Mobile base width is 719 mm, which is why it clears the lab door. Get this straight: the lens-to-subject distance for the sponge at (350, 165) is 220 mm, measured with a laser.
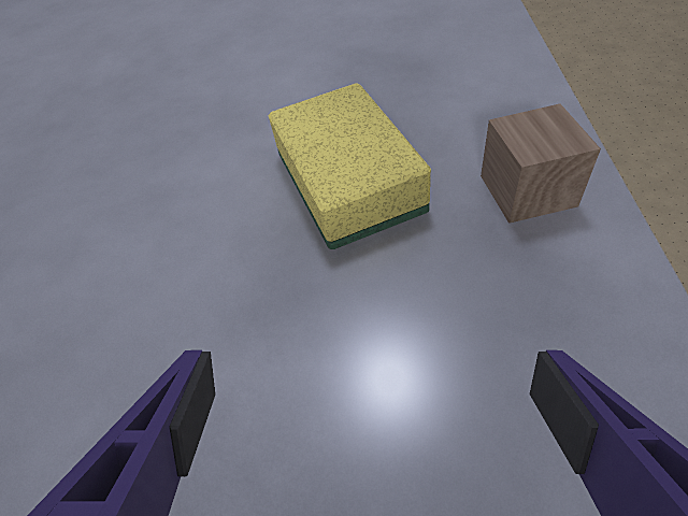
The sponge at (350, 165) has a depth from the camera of 220 mm.
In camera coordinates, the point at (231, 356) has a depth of 198 mm.
